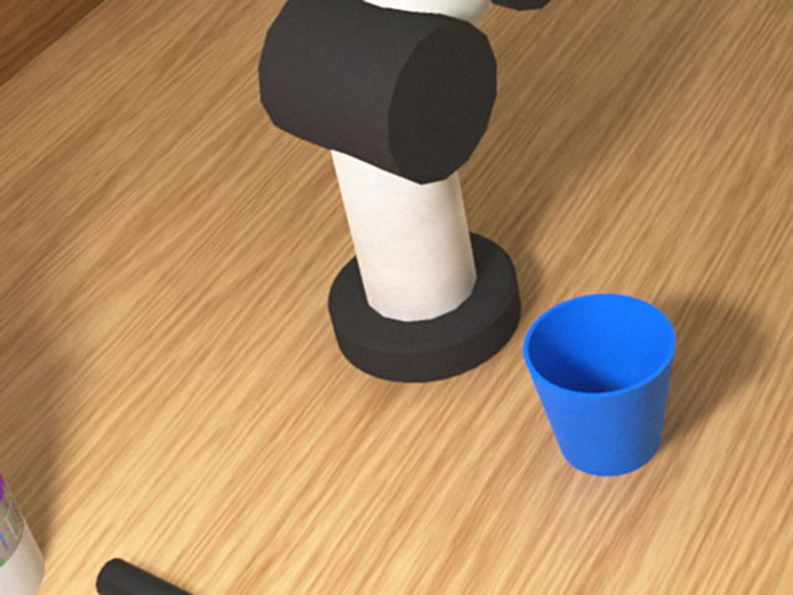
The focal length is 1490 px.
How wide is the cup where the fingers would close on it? The cup measures 8.1 cm across.
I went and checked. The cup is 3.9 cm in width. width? The cup has a width of 3.9 cm.
